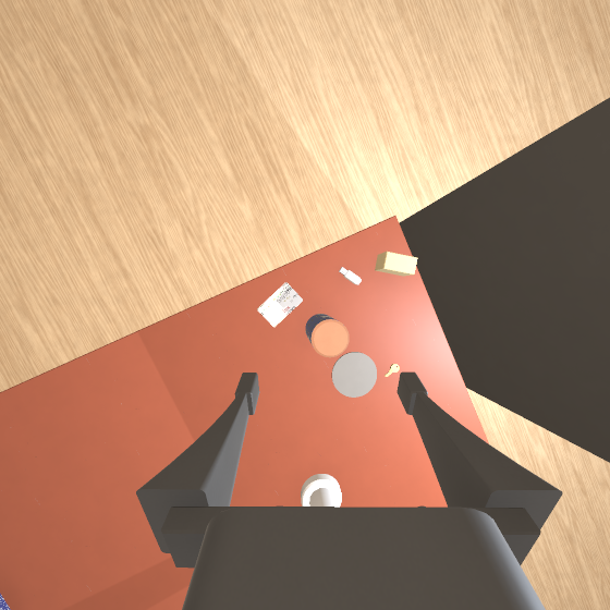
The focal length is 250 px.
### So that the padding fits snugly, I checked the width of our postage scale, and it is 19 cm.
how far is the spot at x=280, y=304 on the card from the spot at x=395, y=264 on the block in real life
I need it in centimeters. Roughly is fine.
25 cm

